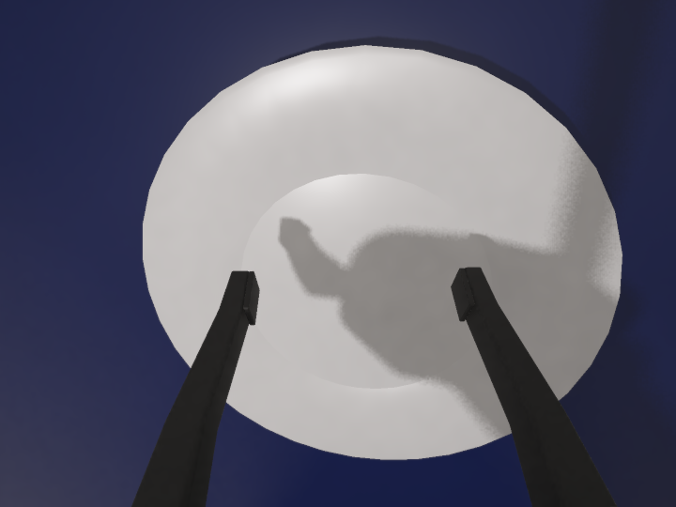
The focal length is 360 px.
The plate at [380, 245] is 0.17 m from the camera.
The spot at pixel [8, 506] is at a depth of 0.372 m.
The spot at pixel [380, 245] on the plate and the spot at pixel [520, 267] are 0.063 m apart.
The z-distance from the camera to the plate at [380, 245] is 0.17 m.
